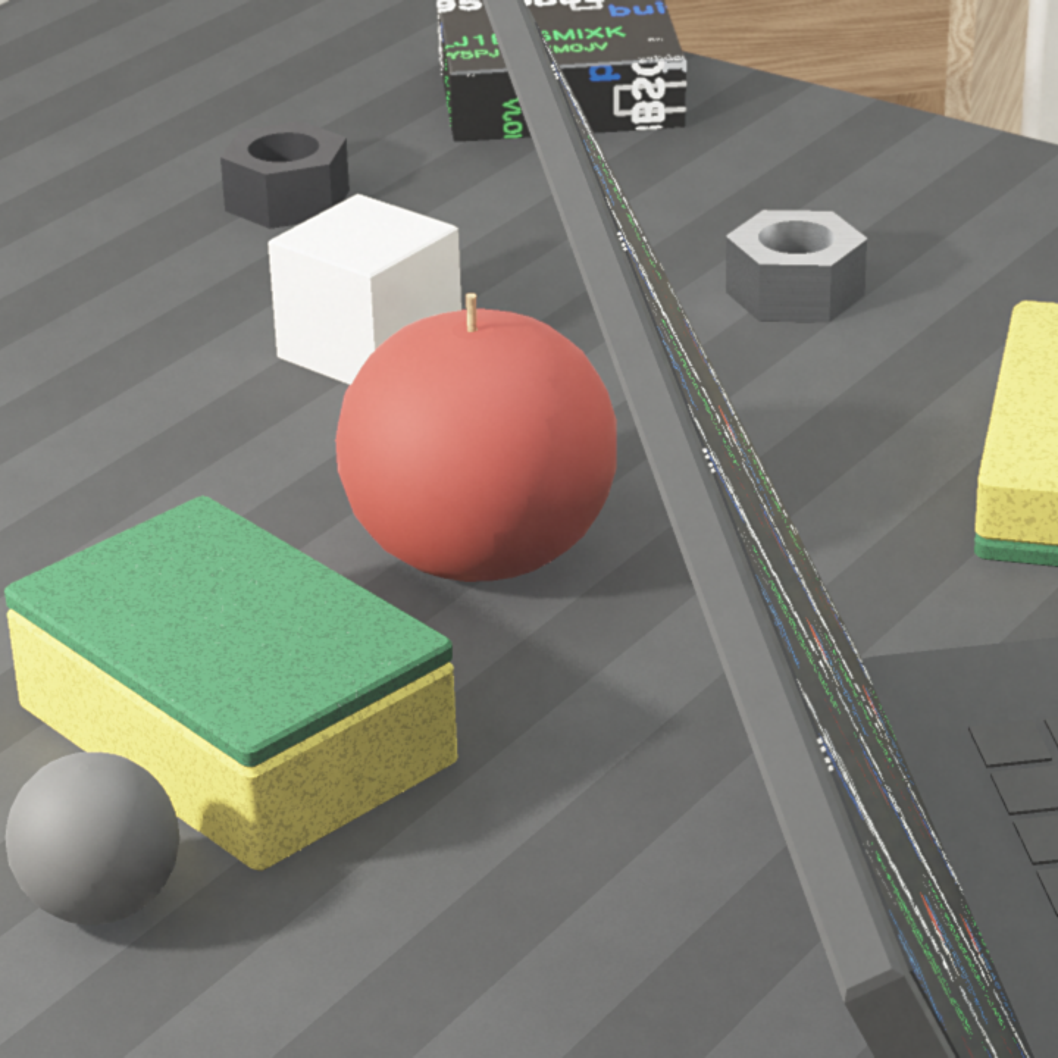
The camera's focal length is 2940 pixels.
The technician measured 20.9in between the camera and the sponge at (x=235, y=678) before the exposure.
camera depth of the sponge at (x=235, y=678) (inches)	20.9
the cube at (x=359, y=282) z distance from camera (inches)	26.1
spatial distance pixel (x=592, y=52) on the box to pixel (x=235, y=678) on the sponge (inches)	12.4
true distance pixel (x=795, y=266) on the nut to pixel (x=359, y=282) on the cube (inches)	4.2
